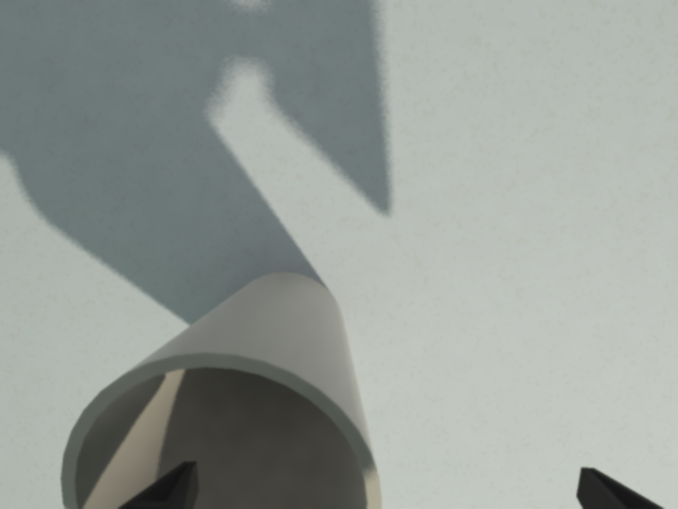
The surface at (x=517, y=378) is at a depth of 19.3 centimetres.
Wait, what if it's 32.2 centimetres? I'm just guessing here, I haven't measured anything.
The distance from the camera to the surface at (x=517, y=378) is 19.3 centimetres.
